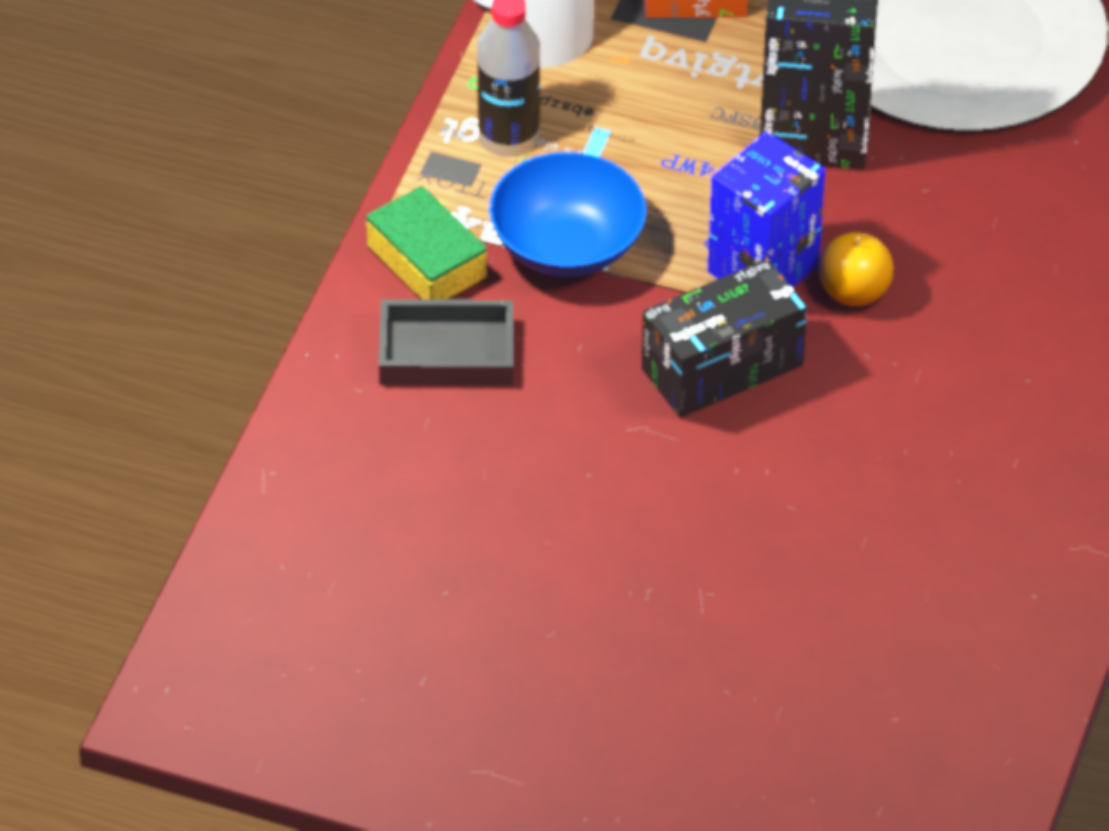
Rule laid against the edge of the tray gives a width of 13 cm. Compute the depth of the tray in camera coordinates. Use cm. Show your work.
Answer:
True size = 13.0 cm, as given
Edge pixels: (380, 341), (512, 343)
Apparent size = √((512 − 380)² + (343 − 341)²) = 132 px
Focal length ≈ 5260 px
Depth = focal length × true size ÷ apparent size = 5260 × 13.0 ÷ 132 = 518.0 cm
